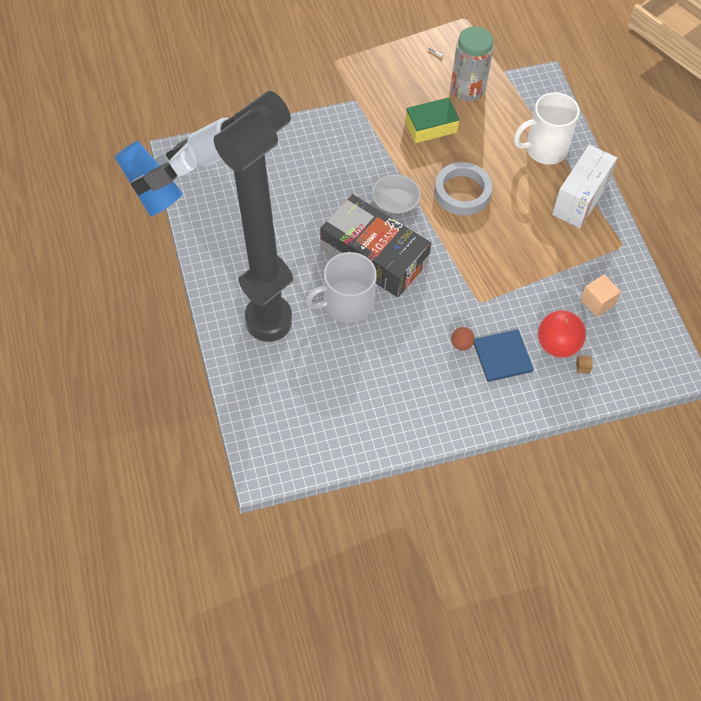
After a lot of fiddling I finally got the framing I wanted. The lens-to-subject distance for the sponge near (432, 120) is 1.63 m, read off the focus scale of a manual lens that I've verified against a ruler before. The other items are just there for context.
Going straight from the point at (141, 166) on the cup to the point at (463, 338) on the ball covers 0.46 m.
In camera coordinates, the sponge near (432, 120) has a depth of 1.63 m.
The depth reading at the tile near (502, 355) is 1.47 m.
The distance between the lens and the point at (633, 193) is 2.28 m.
